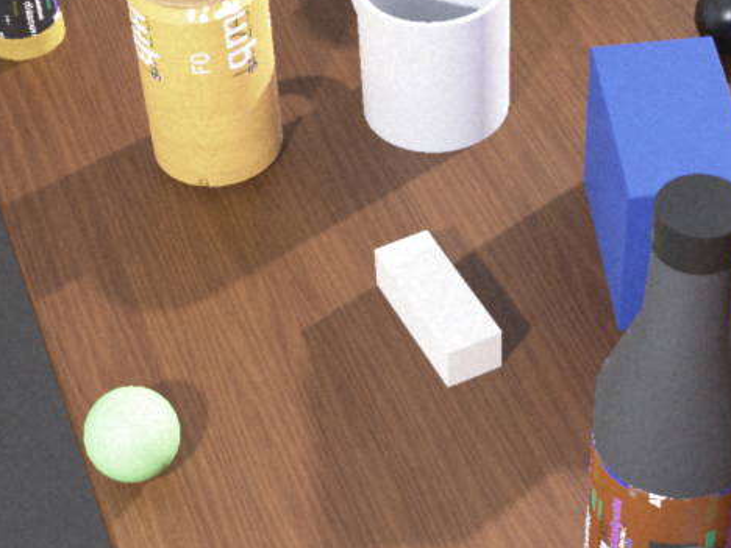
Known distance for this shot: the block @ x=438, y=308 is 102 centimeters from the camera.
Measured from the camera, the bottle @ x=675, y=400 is 75.5 centimeters away.
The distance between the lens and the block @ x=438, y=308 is 102 centimeters.
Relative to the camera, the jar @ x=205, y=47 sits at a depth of 105.3 centimeters.
